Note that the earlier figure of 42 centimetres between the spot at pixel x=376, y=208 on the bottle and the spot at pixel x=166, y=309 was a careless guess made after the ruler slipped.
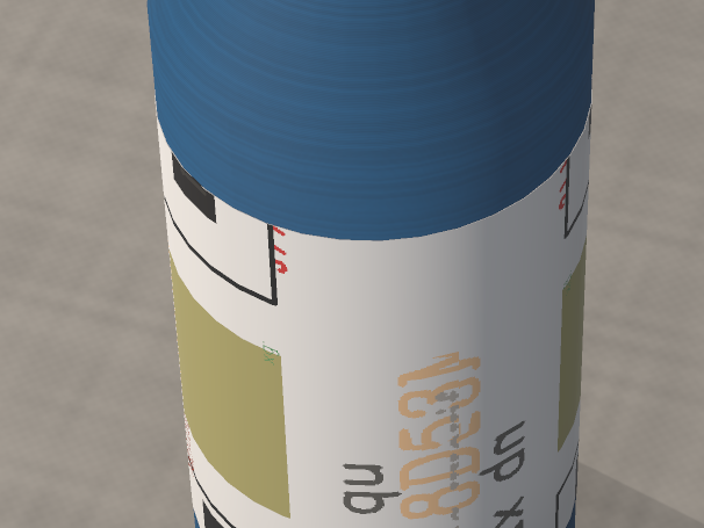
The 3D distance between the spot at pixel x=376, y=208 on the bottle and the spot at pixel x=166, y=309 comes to 13.5 centimetres.
